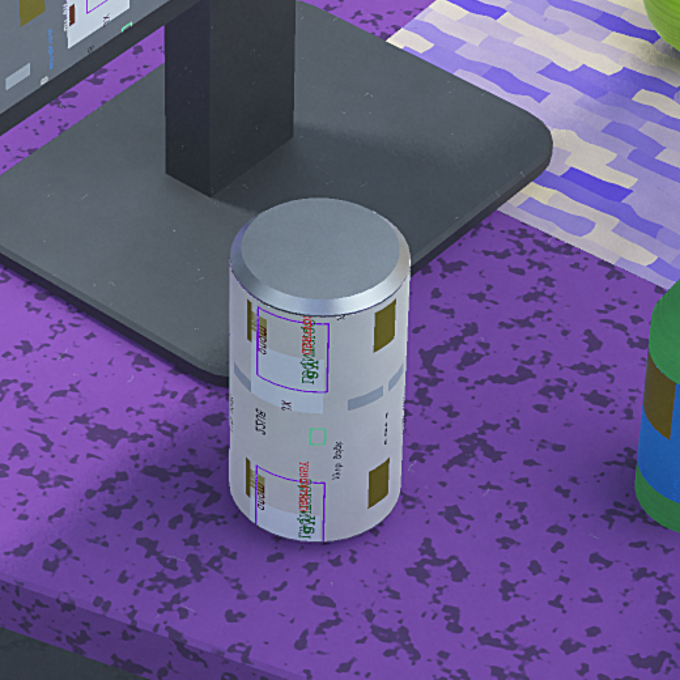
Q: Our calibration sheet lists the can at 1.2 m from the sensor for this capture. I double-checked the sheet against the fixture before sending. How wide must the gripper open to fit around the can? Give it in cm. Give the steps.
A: Distance from the camera = 120.0 cm (your figure)
Endpoints: (229, 369), (404, 371)
Size in pixels = √((404 - 229)² + (371 - 369)²) = 175 px
Focal length ≈ 3530 px
Real size = distance from the camera × size in pixels / focal length = 120.0 × 175 / 3530 = 5.9 cm
